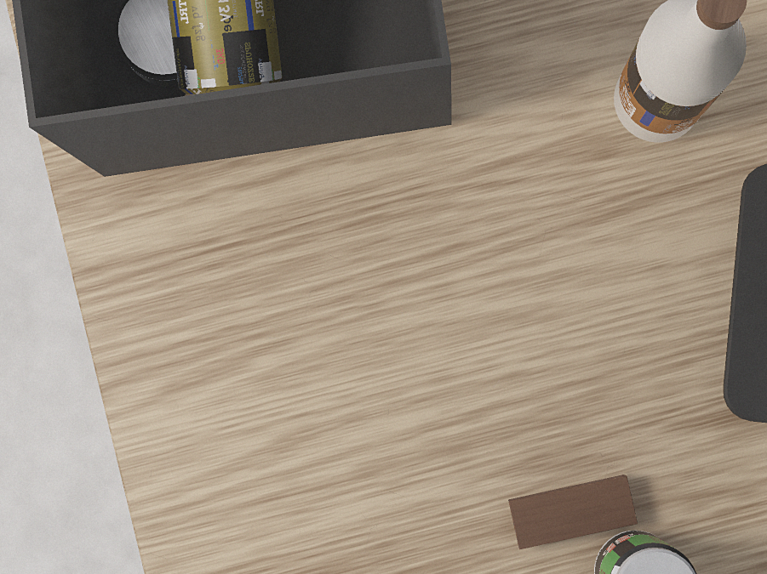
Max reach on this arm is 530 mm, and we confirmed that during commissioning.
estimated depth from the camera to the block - 1189 mm
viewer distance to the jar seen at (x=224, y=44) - 1124 mm
